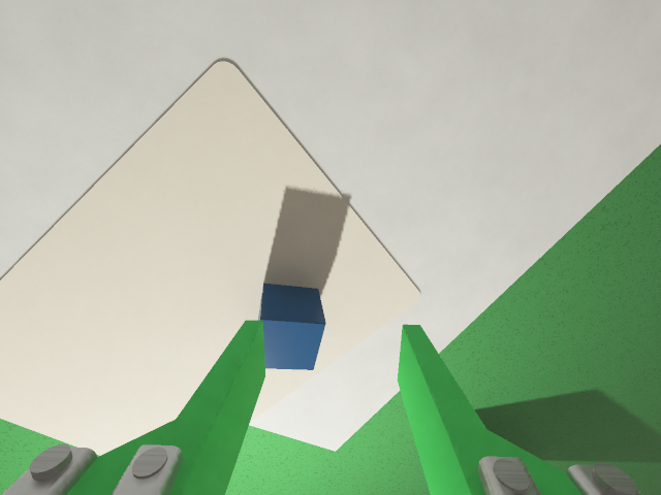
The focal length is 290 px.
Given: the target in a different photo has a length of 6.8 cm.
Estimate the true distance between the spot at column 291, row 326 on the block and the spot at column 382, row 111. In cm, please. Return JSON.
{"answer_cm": 17.4}
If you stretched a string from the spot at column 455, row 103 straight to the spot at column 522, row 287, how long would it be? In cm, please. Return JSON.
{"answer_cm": 122}
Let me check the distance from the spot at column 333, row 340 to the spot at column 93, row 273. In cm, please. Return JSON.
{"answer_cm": 21.7}
